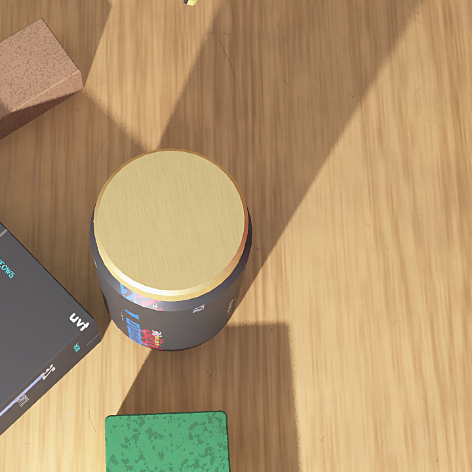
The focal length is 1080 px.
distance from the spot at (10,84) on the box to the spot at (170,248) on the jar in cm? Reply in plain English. I'd say 19 centimeters.
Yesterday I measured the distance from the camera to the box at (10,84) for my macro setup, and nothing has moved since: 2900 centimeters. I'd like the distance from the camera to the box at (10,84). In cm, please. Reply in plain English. 2900 centimeters can't be right. It looks like about 64.5 centimeters.
